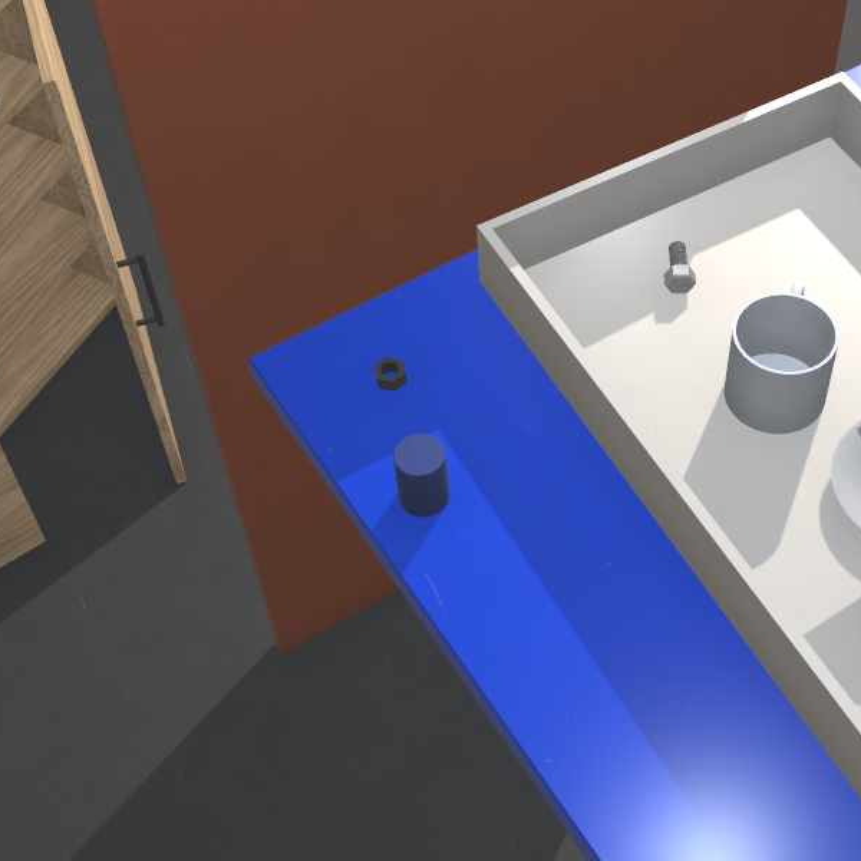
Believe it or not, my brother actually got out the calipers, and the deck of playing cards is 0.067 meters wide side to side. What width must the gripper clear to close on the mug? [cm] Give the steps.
Depth ≈ 132.8 cm
Edges: (729, 350), (833, 365)
Size in pixels = √((833 - 729)² + (365 - 350)²) = 105 px
Focal length ≈ 1610 px
Physical size = depth · size in pixels / focal length = 132.8 · 105 / 1610 = 8.7 cm
